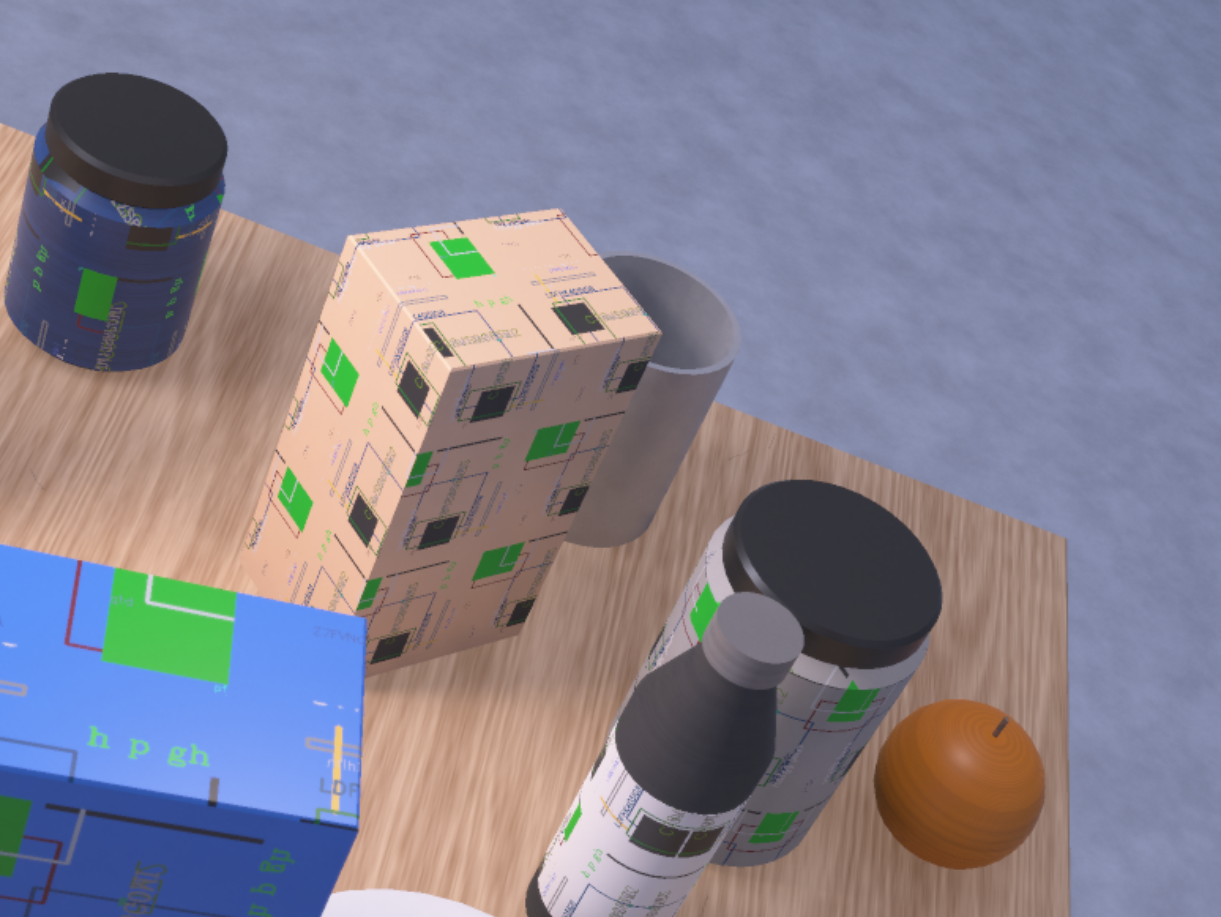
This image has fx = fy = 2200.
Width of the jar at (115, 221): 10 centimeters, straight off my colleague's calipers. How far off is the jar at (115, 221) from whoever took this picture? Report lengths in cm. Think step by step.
Real size = 10.0 cm (given)
Edges: (23, 203), (210, 242)
Size in the image = sqrt((210 - 23)**2 + (242 - 203)**2) = 191 px
Depth = focal length * real size / size in the image = 2200 * 10.0 / 191 = 115.2 cm
